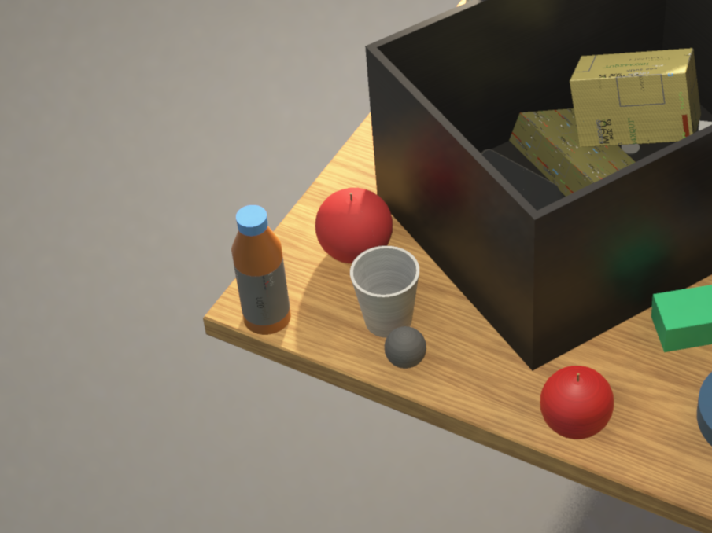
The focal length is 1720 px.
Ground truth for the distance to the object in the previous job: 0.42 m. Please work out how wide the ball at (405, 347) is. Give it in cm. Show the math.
Depth ≈ 171.9 cm
Edges: (384, 347), (426, 347)
Size in the image = 426 − 384 = 42 px
Real size = depth × size in the image ÷ focal length = 171.9 × 42 ÷ 1720 = 4.2 cm
